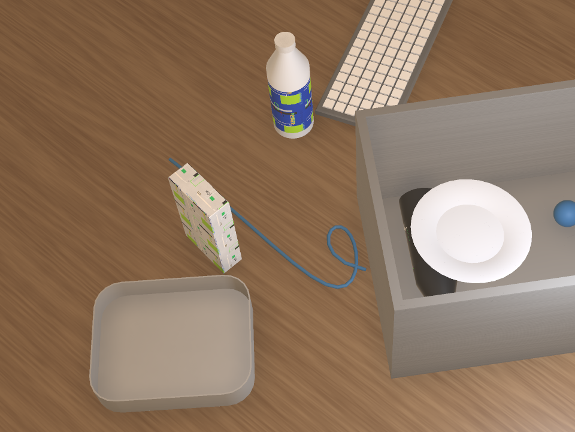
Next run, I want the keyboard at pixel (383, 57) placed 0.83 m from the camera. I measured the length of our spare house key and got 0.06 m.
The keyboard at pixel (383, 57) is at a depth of 1.68 m.
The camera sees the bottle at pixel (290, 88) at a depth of 1.52 m.
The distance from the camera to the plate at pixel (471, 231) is 1.45 m.
